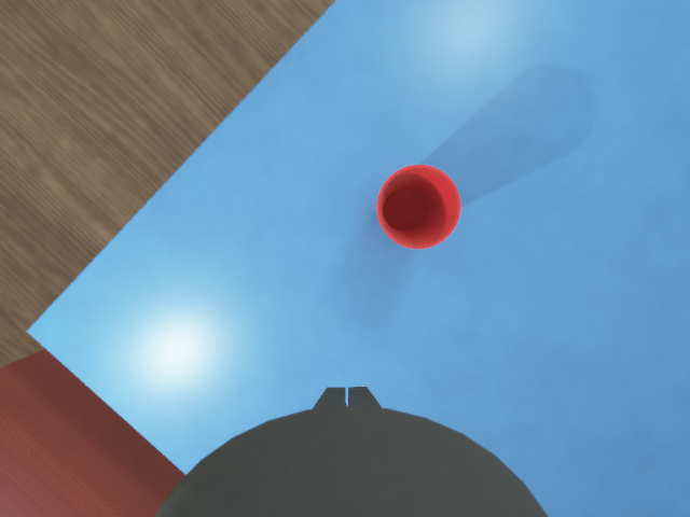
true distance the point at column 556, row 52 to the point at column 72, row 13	1182 millimetres
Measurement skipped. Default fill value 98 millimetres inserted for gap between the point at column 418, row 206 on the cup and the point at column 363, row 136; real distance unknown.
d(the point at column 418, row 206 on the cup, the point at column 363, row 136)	102 millimetres
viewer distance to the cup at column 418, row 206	502 millimetres
